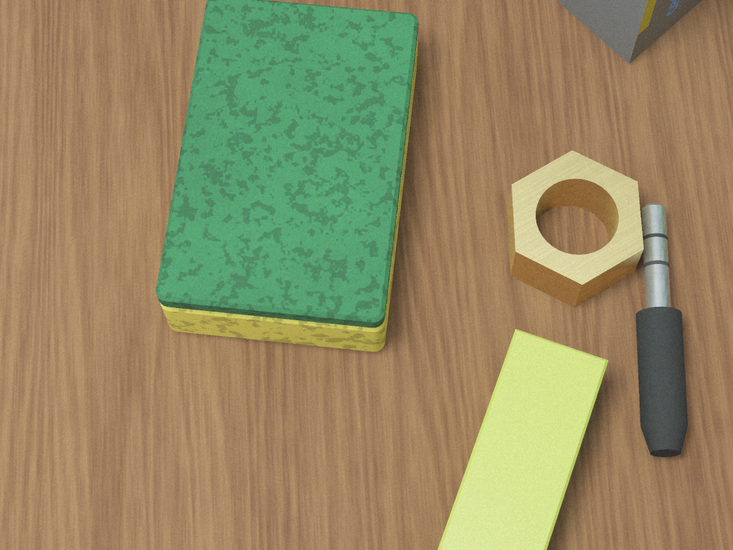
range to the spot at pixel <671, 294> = 393mm
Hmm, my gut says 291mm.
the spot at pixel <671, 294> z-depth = 393mm
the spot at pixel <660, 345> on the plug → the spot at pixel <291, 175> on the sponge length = 101mm
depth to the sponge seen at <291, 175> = 379mm
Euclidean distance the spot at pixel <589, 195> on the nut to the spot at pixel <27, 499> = 162mm
